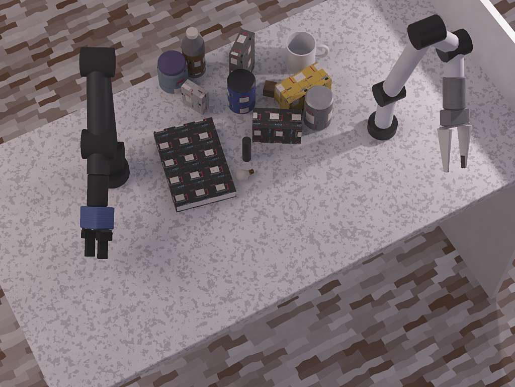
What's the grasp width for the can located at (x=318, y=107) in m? The width of the can located at (x=318, y=107) is 0.07 m.
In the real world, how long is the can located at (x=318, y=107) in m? The span of the can located at (x=318, y=107) along its longest direction is 0.12 m.
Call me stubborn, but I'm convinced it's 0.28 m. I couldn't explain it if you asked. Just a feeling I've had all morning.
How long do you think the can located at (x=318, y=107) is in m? The overall length of the can located at (x=318, y=107) works out to 0.12 m.
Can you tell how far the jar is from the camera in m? Relative to the camera, the jar sits at a depth of 2.92 m.
